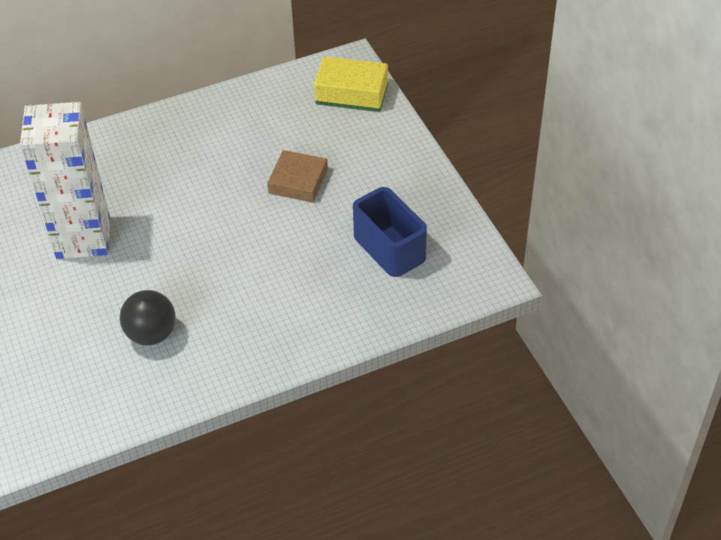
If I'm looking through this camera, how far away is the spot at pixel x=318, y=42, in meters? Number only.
3.3
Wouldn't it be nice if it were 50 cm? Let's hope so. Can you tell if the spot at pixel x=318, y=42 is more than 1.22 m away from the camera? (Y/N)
Y
